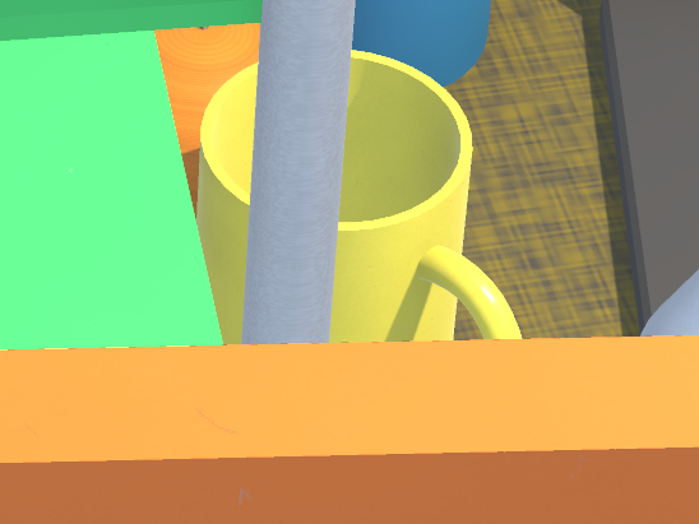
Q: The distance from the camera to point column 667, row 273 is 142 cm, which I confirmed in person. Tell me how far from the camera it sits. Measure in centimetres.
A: 142 cm
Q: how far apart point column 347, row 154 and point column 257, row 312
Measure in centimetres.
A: 32 cm
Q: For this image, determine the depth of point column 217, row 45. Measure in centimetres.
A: 138 cm
